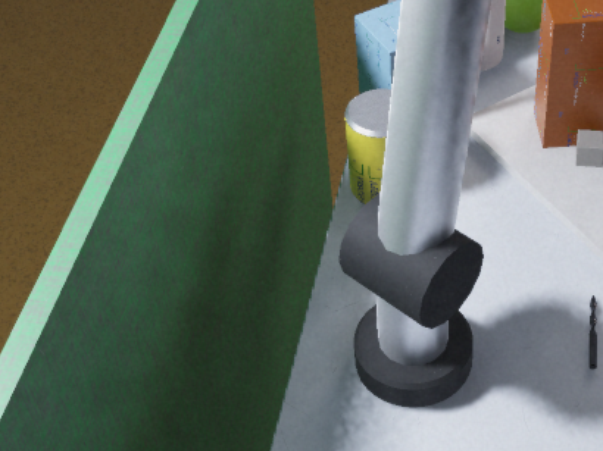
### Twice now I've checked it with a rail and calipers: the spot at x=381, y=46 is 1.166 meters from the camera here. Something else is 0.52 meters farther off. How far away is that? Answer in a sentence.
Going by the figure you gave, it's 1.686 meters.

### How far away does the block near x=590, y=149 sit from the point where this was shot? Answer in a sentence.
The distance from the camera to the block near x=590, y=149 is 1.158 meters.

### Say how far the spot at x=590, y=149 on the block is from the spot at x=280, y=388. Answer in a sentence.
The Euclidean distance from the spot at x=590, y=149 on the block to the spot at x=280, y=388 measures 0.591 meters.

